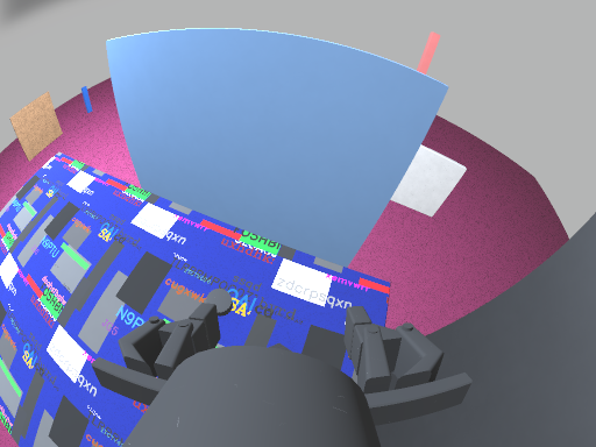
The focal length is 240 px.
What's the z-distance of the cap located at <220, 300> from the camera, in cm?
31.9 cm.

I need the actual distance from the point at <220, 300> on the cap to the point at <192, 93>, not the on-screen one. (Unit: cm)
59.5 cm.

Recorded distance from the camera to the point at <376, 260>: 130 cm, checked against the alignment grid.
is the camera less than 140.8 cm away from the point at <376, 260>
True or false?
True.

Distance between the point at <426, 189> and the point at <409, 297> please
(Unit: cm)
77.8 cm.

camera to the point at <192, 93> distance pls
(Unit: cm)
58.3 cm.

